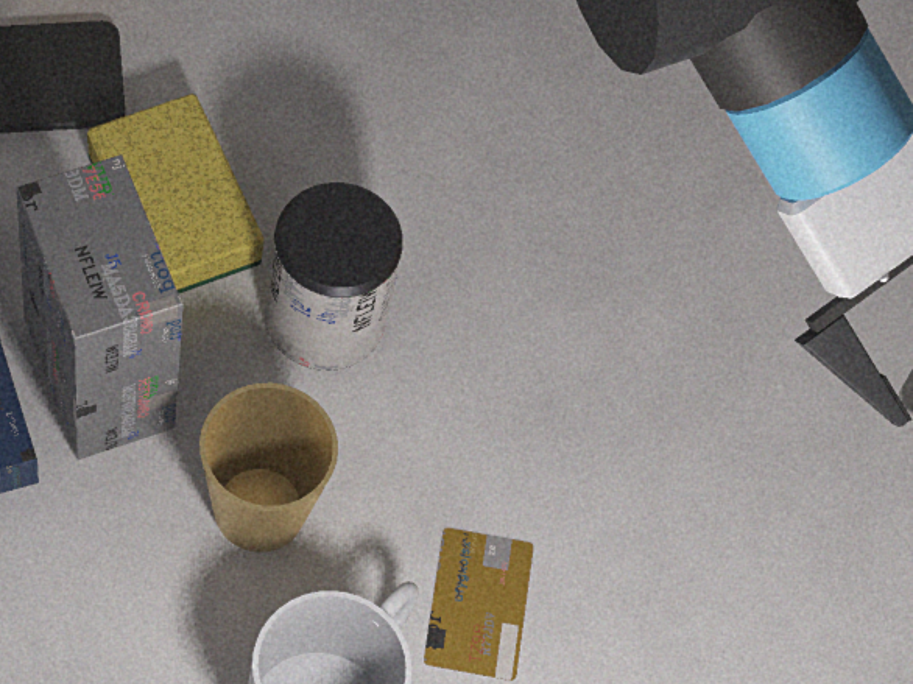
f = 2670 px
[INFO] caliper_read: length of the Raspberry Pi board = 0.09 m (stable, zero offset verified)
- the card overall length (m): 0.08
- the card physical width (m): 0.05
